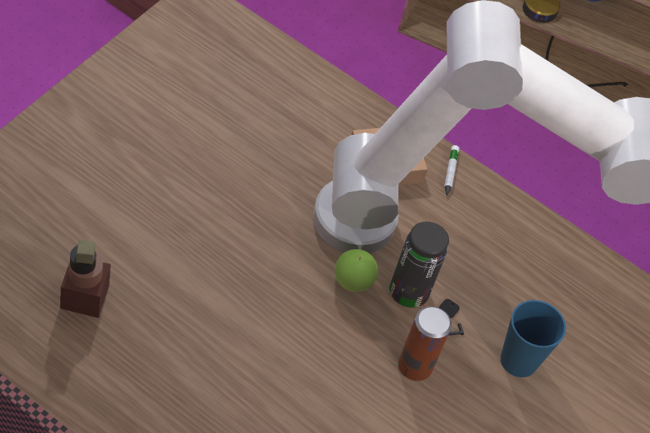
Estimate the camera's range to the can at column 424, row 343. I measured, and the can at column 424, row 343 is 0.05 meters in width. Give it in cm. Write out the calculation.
Real size: about 5.0 cm (as stated)
Edge pixels: (407, 336), (441, 350)
Apparent size = sqrt((441 - 407)^2 + (350 - 336)^2) = 37 px
Focal length: about 1480 px
Distance = focal length * real size / apparent size = 1480 * 5.0 / 37 = 200.0 cm
